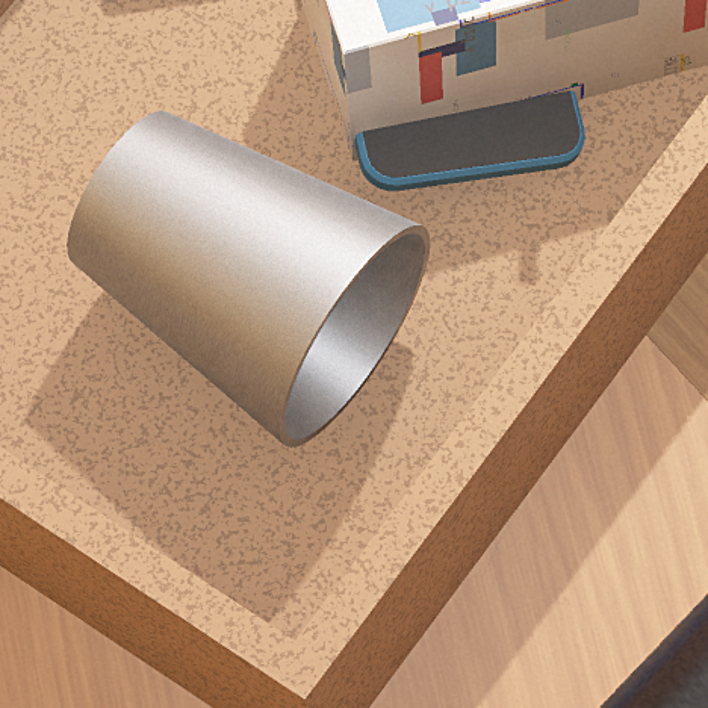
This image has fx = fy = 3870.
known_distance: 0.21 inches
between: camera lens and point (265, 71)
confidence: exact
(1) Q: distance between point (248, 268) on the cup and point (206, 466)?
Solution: Around 3.4 inches.
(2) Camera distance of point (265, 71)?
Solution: That 0.21 inches doesn't fit this picture. I'd estimate 51.8 inches.
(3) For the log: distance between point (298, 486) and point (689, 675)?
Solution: Around 18 inches.
